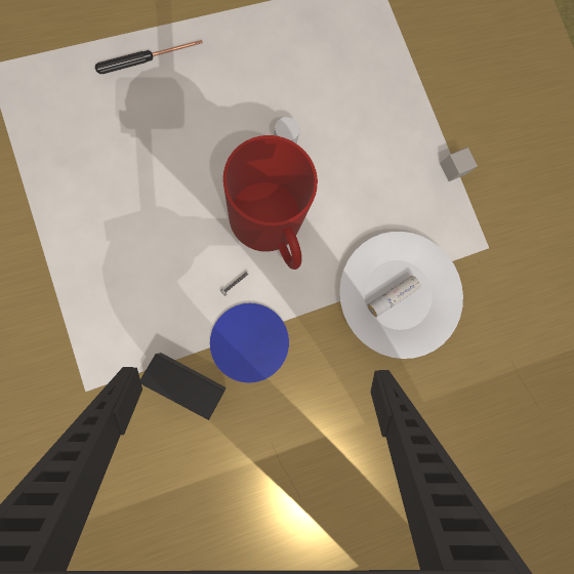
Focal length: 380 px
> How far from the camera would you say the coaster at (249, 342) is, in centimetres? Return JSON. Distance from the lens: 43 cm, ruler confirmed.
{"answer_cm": 43}
